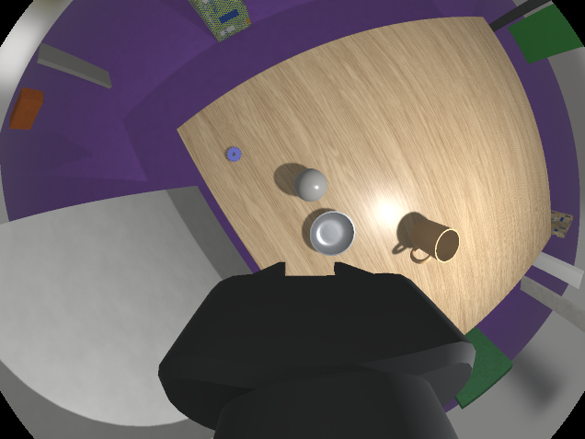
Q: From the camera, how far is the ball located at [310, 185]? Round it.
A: 15 inches
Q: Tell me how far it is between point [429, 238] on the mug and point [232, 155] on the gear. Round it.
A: 18 inches
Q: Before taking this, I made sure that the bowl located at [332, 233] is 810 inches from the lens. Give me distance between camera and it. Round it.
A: It looks closer to 18 inches, so I'd double-check that 810 inches.
